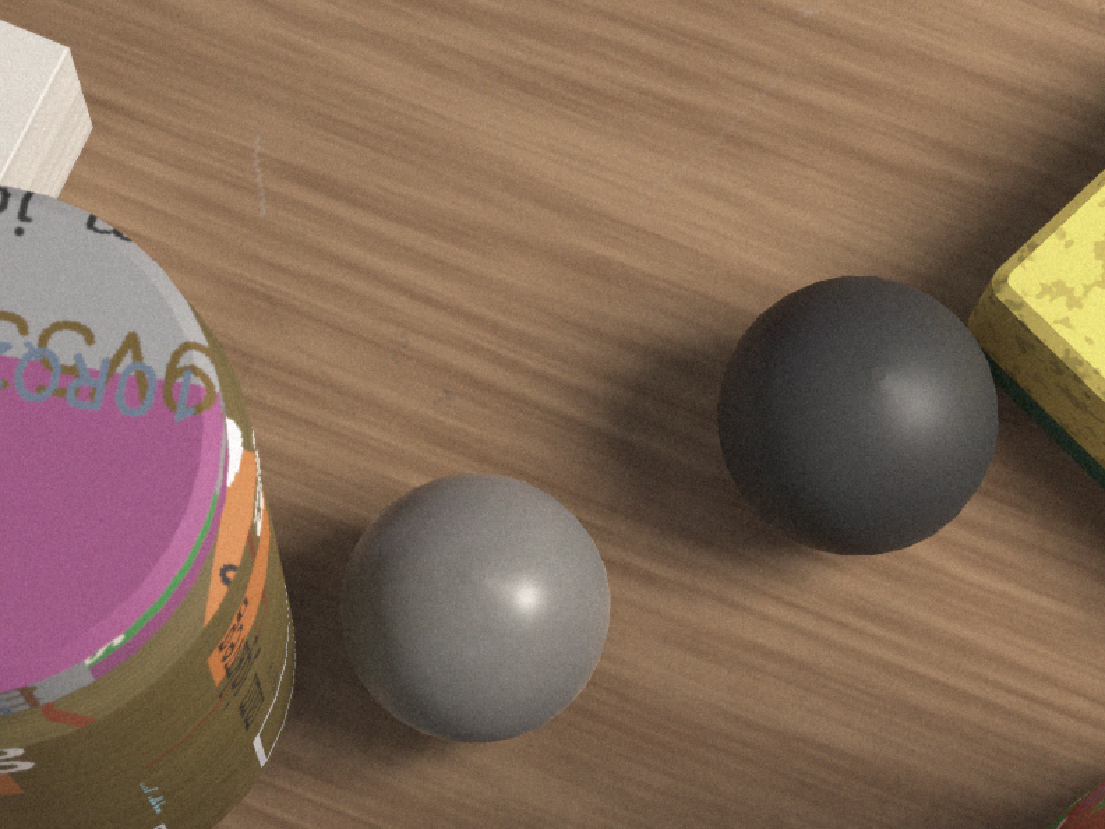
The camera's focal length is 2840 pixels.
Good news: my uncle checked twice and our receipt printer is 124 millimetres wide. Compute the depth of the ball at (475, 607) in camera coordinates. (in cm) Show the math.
Real span ≈ 3.9 cm
Edge pixels: (343, 630), (607, 586)
Span in the image = sqrt((607 - 343)^2 + (630 - 586)^2) = 268 px
Depth = focal length * real span / span in the image = 2840 * 3.9 / 268 = 41.3 cm
